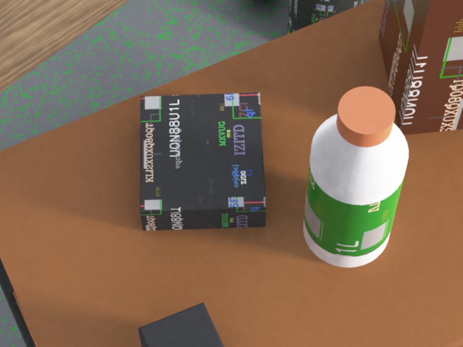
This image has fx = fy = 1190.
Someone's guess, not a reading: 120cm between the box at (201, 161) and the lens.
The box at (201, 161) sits 73.5cm from the camera.
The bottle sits 64cm from the camera.
